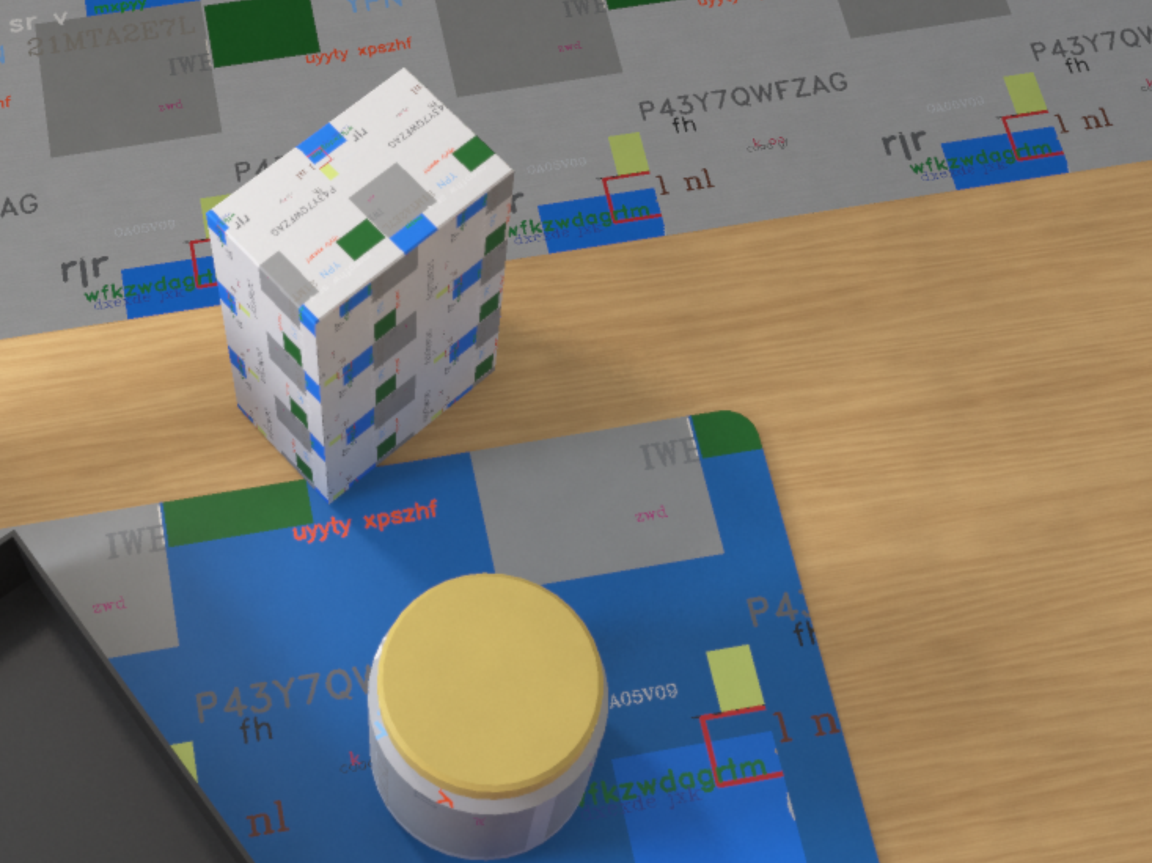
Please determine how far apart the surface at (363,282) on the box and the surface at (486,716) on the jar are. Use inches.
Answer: Around 6.3 in
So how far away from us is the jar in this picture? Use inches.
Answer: Around 28.7 in
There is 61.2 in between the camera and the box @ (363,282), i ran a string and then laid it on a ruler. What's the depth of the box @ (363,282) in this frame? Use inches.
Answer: 61.2 in
